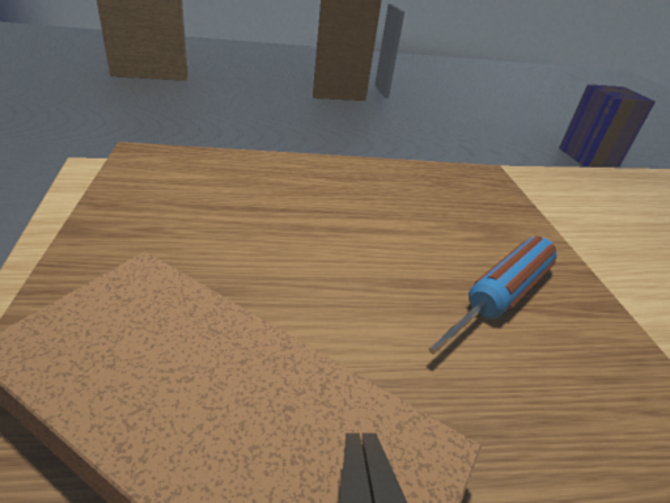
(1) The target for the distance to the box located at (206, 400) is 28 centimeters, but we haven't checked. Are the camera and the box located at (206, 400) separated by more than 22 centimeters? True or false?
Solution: False.
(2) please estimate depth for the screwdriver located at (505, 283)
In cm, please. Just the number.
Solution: 24
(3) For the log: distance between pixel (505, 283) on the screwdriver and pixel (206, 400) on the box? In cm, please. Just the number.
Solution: 16
